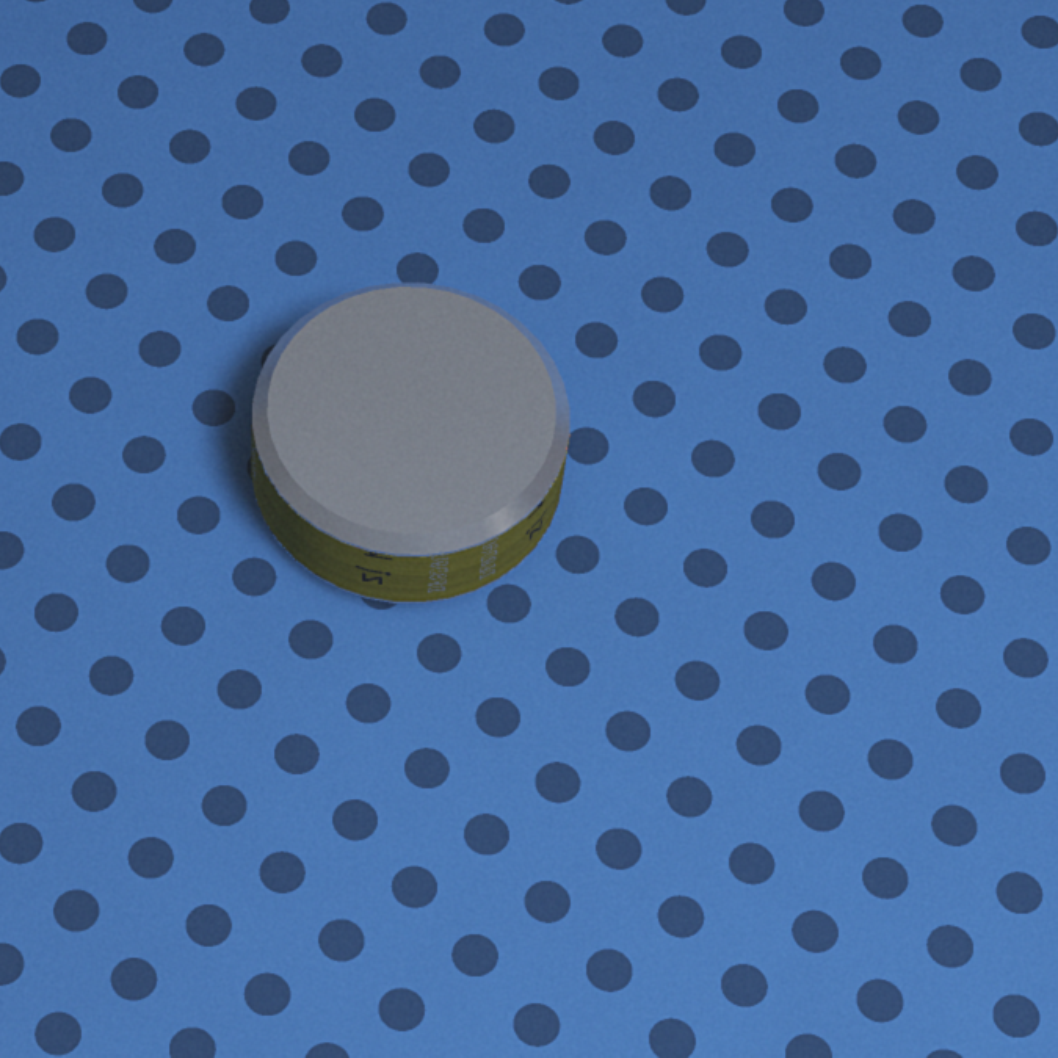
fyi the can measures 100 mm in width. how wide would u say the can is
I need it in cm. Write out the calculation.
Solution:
Physical span ≈ 10.0 cm, as given
Answer: 10.0 cm
